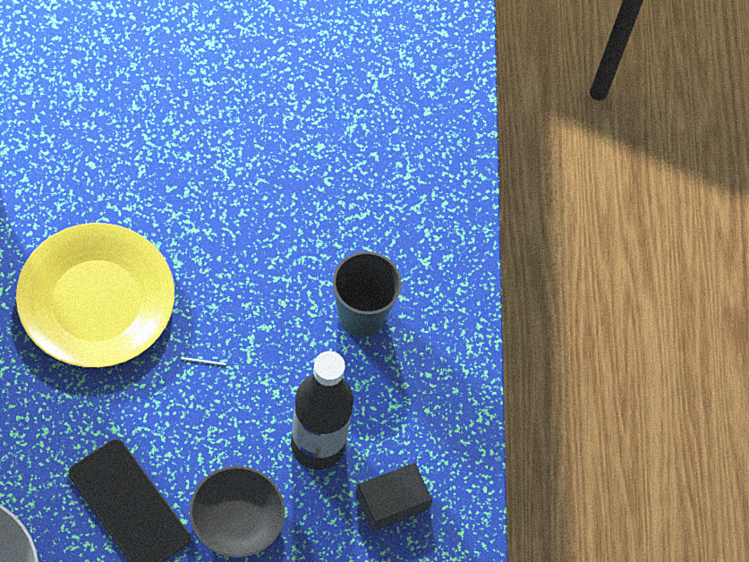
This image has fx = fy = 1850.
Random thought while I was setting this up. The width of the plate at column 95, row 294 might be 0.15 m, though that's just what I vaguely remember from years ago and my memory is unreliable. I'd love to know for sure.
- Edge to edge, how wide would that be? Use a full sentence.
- The physical width of the plate at column 95, row 294 comes out to 0.18 m.
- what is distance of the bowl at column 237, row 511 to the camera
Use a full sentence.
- Measured from the camera, the bowl at column 237, row 511 is 2.01 m away.
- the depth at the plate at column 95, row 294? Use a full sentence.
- The distance between the lens and the plate at column 95, row 294 is 2.1 m.
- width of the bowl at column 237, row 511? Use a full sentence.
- The width across the bowl at column 237, row 511 works out to 0.1 m.
